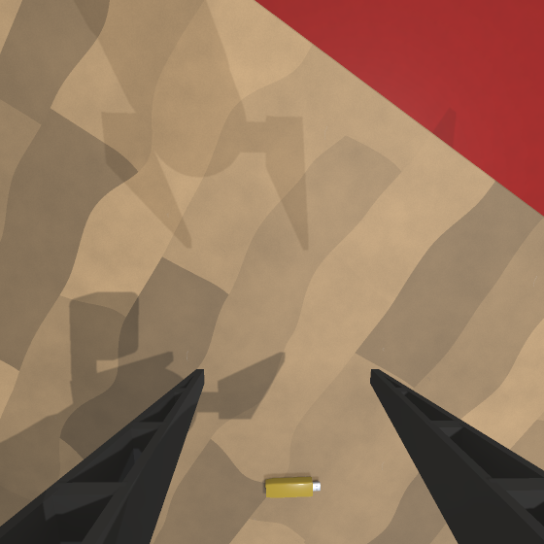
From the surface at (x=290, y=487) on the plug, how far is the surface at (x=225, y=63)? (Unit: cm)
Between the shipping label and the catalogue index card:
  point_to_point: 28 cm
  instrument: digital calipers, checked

32.9 cm

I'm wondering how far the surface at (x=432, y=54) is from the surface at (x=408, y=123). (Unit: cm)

It comes to 94.5 cm.

